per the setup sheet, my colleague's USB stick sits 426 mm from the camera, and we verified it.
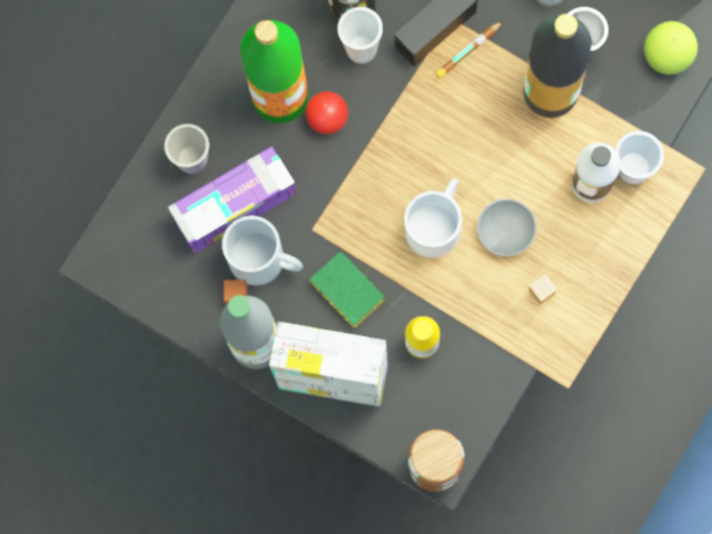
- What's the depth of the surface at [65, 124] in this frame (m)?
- 3.89 m.
